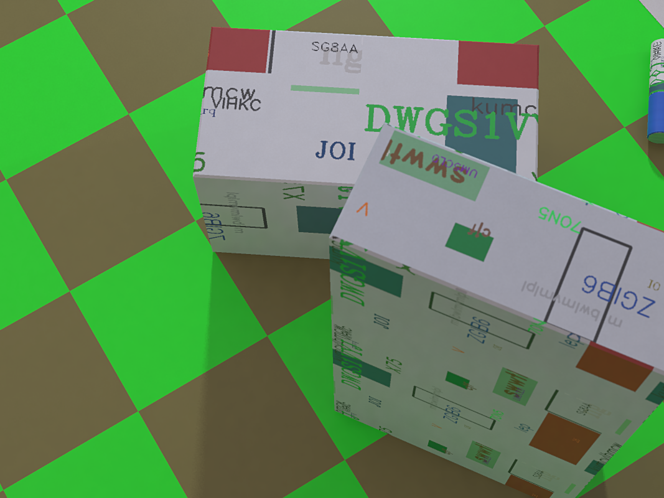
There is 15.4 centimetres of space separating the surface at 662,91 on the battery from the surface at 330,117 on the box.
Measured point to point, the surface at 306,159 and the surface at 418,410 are 9.4 centimetres apart.
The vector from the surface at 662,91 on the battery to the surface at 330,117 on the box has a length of 15.4 centimetres.
